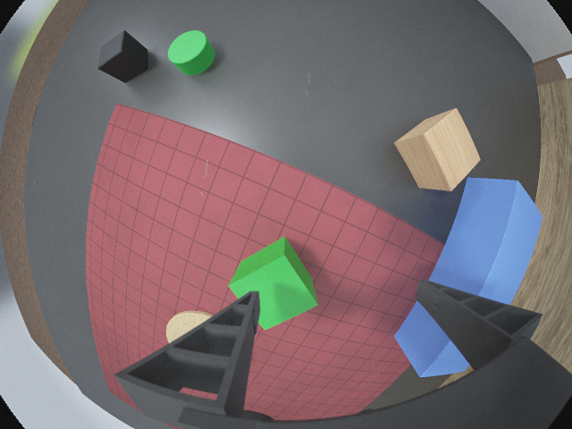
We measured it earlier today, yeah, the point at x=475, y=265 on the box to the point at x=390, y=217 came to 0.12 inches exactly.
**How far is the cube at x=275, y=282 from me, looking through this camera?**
5 inches.

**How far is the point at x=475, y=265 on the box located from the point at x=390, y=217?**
Roughly 3.6 inches. The 0.12 inches figure must have the wrong number or unit.

